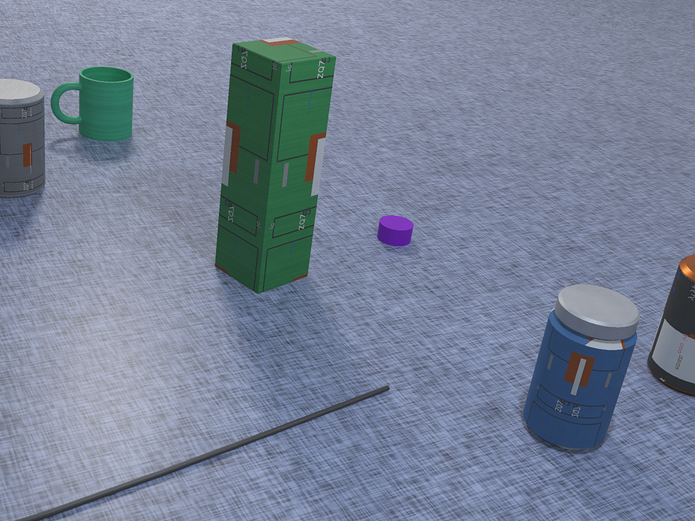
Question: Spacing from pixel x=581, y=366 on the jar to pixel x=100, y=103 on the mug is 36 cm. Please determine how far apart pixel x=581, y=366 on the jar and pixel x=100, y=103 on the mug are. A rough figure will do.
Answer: 36 cm.

